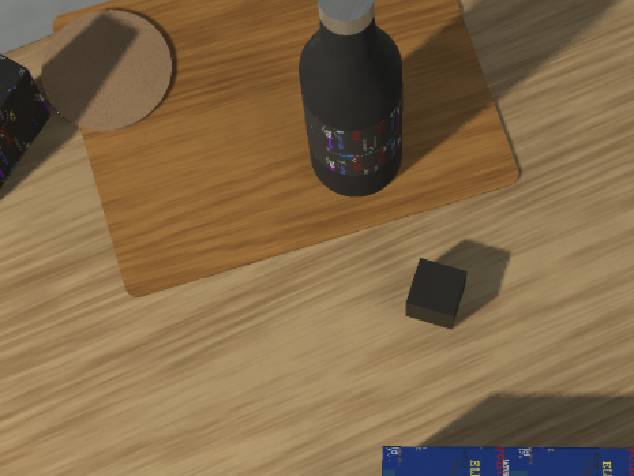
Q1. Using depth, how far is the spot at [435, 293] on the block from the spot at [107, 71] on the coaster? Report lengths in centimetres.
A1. ~26.9 cm

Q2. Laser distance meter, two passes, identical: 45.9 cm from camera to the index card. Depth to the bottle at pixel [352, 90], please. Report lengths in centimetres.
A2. ~98.4 cm

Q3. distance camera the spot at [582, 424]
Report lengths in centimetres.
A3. ~108 cm

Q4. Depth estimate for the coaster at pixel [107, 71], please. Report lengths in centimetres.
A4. ~116.2 cm

